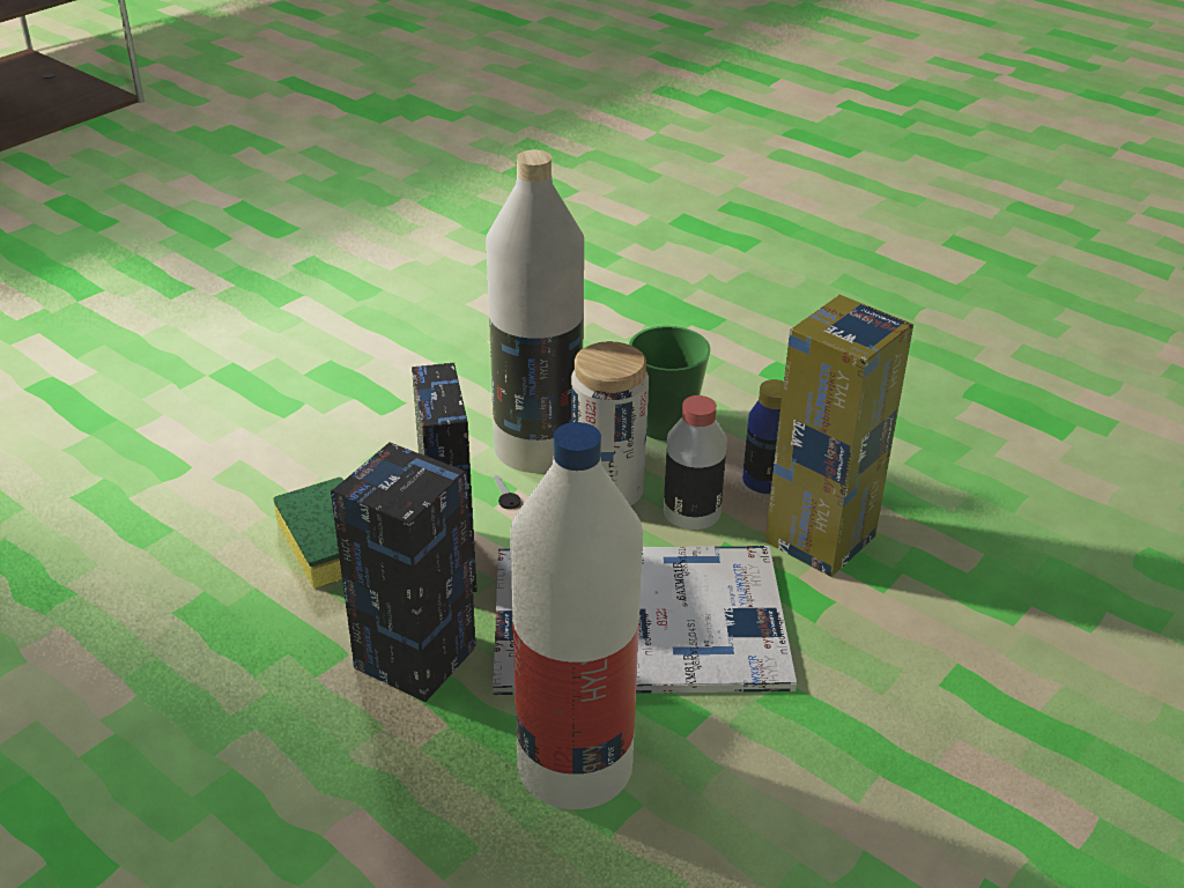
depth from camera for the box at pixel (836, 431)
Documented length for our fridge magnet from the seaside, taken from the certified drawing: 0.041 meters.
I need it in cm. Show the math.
True size ≈ 24.1 cm
Edge pixels: (809, 564), (856, 301)
Size in pixels = √((856 - 809)² + (564 - 301)²) = 267 px
Focal length ≈ 1370 px
Distance = focal length × true size / size in pixels = 1370 × 24.1 / 267 = 123.7 cm
